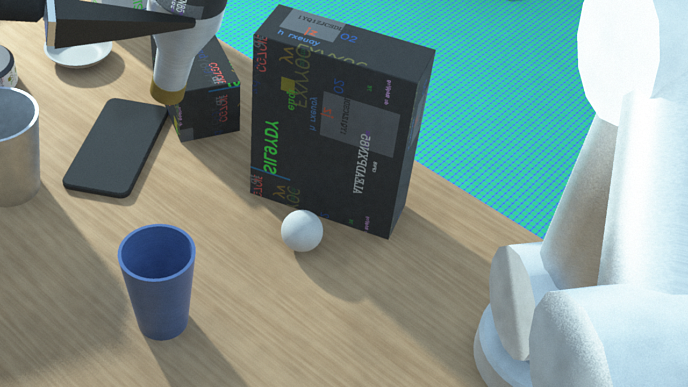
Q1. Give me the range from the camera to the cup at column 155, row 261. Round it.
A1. Approximately 80 centimeters

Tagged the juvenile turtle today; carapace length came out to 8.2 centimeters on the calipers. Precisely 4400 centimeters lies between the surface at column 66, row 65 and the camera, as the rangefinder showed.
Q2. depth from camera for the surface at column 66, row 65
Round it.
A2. It looks closer to 106 centimeters, so I'd double-check that 4400 centimeters.

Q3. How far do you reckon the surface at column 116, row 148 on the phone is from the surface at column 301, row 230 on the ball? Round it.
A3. Approximately 25 centimeters

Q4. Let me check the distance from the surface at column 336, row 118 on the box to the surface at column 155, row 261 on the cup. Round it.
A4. Approximately 22 centimeters

